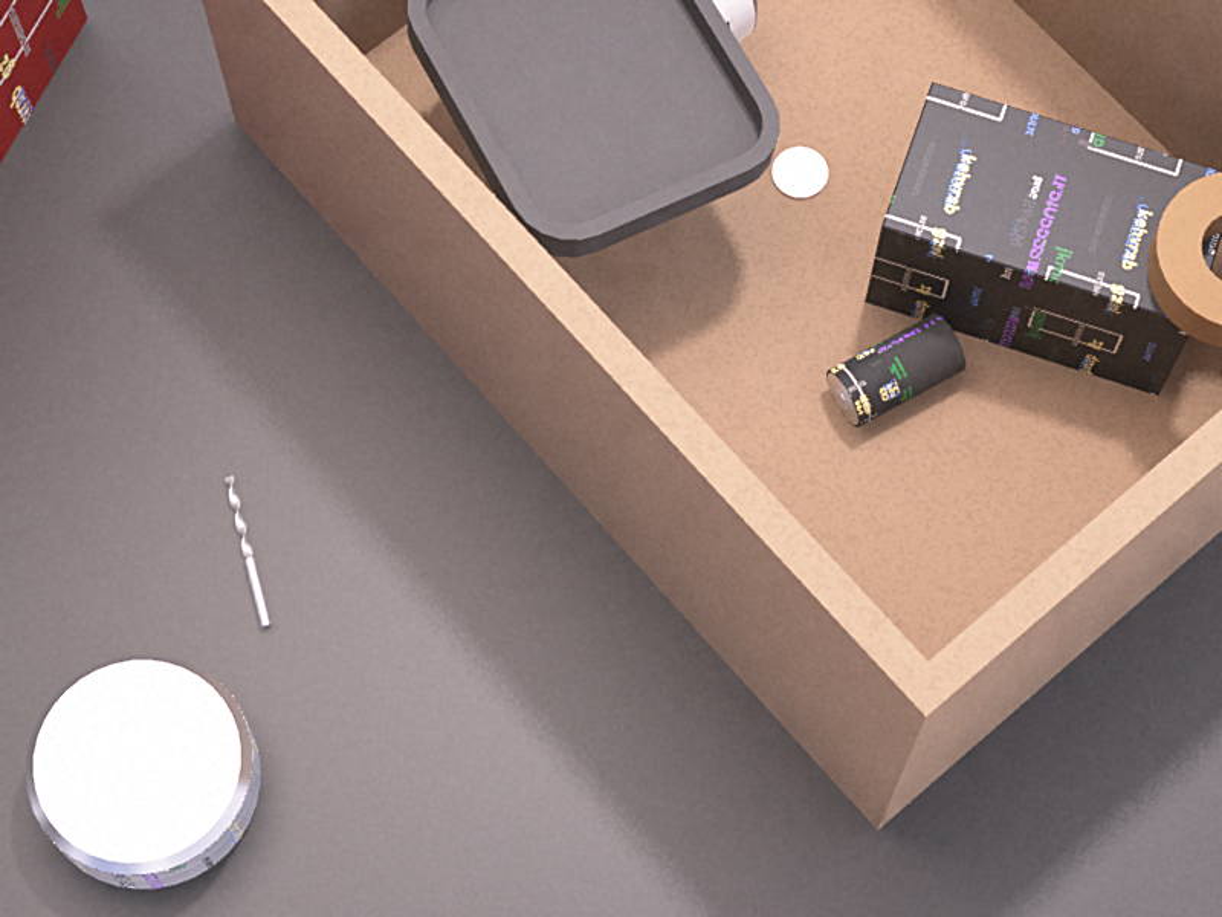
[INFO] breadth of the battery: 0.025 m
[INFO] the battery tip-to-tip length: 0.055 m
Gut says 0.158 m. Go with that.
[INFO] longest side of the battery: 0.055 m
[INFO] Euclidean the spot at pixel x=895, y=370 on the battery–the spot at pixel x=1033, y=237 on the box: 0.078 m
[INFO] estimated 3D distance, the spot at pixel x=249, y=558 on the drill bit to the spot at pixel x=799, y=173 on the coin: 0.278 m
